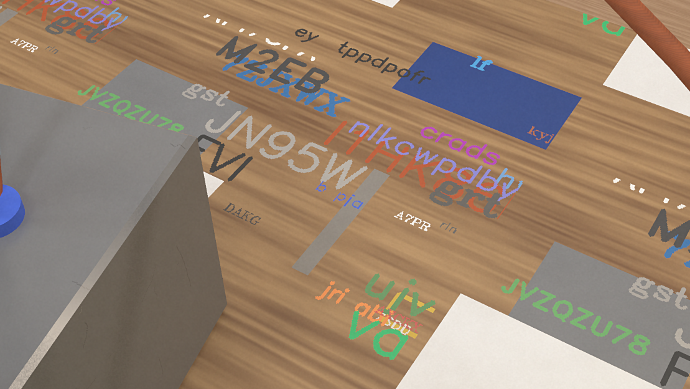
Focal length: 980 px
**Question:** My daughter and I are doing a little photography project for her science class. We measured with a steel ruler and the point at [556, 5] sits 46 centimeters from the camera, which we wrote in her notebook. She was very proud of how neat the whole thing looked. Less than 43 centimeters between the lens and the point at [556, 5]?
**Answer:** No.

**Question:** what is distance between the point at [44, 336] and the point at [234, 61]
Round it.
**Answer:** 22 centimeters.

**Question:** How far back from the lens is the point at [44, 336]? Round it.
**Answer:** 24 centimeters.

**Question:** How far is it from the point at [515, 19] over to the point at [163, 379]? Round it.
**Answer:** 24 centimeters.

